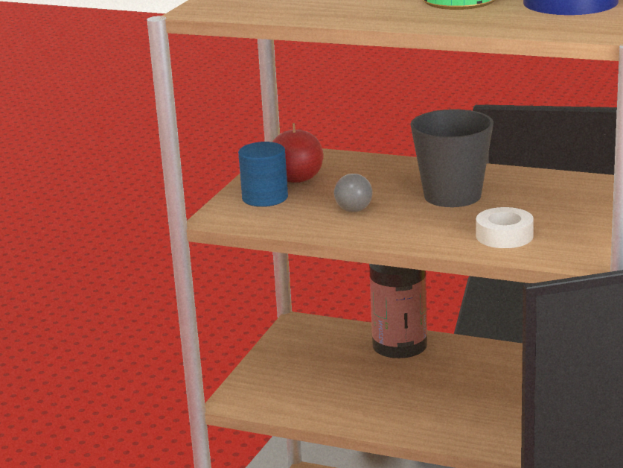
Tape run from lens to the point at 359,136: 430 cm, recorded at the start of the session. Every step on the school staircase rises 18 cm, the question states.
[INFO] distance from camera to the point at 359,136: 430 cm
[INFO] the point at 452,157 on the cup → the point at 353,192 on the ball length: 9 cm
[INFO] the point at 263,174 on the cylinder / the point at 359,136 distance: 313 cm
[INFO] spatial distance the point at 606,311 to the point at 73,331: 239 cm
